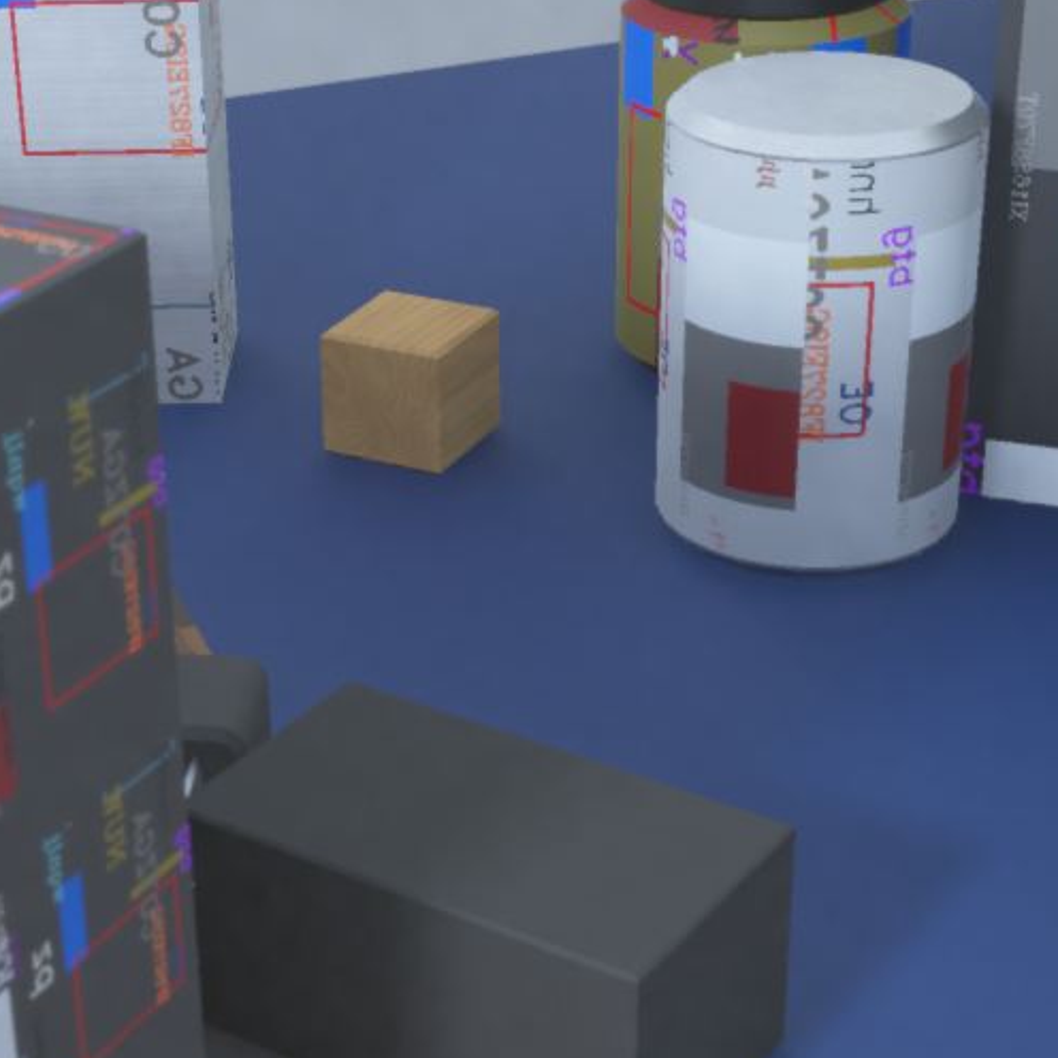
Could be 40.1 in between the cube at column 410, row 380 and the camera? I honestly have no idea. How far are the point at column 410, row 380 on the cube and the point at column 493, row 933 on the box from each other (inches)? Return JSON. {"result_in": 10.9}
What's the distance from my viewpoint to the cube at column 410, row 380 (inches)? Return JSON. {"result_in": 26.8}
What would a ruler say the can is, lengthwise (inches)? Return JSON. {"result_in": 5}
